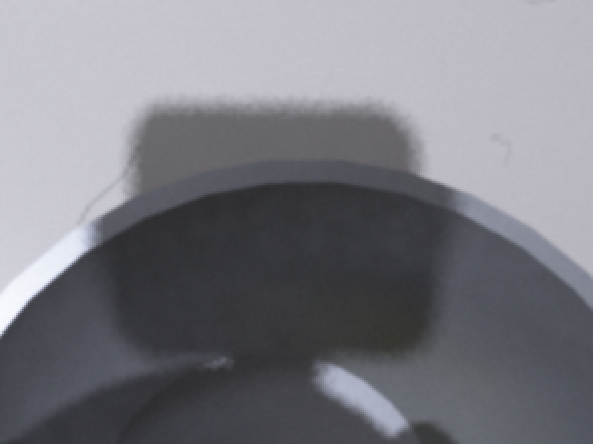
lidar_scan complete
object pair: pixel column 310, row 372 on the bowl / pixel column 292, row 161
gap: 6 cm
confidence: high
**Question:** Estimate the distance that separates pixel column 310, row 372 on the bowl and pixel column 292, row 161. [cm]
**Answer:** 6 cm

